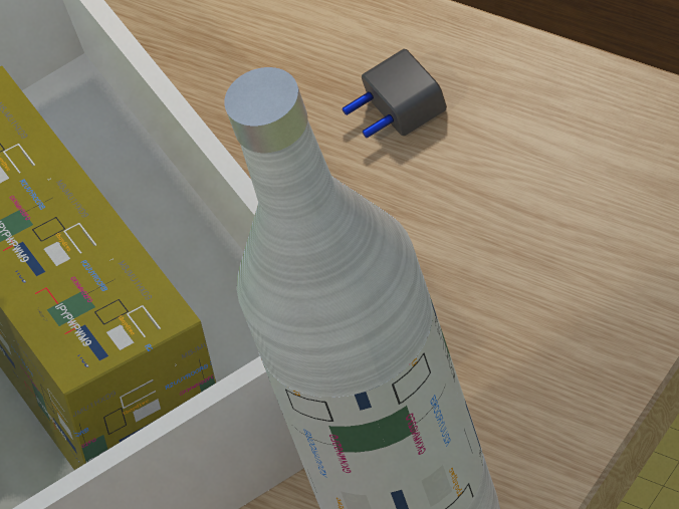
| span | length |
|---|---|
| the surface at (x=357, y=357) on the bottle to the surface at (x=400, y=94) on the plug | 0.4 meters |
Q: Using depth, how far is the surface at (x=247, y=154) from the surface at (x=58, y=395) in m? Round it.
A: Straight line: 0.3 meters.
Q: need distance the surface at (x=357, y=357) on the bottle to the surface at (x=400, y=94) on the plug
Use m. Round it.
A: It comes to 0.4 meters.
